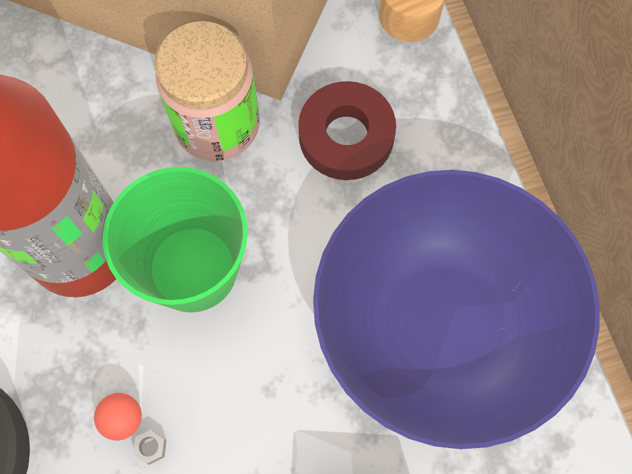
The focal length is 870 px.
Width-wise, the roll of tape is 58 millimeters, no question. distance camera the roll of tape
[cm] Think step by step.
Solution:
Physical size = 5.8 cm, as given
Edge pixels: (299, 130), (395, 130)
Apparent size = 395 − 299 = 96 px
Distance = focal length × physical size / apparent size = 870 × 5.8 / 96 = 52.6 cm
